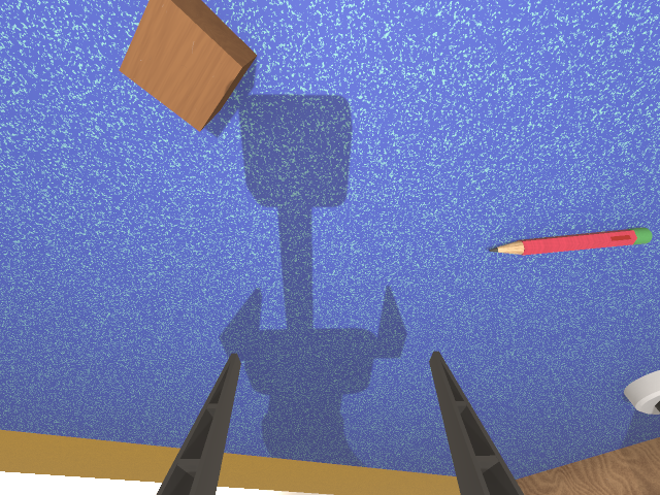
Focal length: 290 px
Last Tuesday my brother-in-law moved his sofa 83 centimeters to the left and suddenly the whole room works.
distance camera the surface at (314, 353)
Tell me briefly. It's 28 centimeters away.
